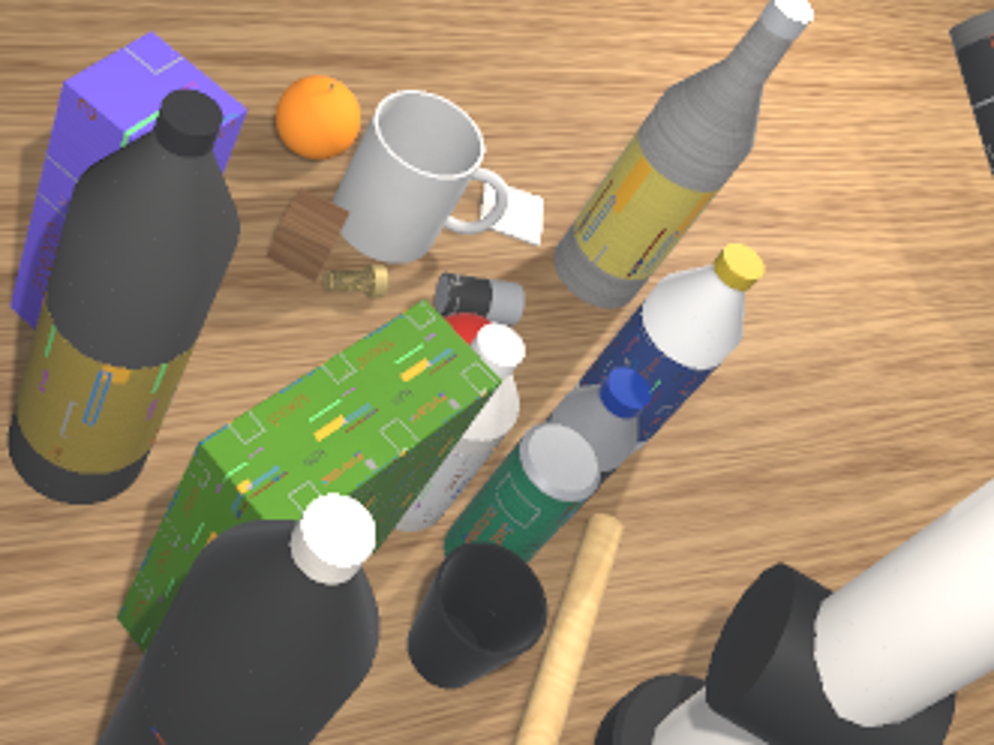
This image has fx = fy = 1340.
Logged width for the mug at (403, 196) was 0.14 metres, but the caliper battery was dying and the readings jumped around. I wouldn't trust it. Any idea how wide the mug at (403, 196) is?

0.115 metres

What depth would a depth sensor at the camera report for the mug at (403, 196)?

0.985 metres

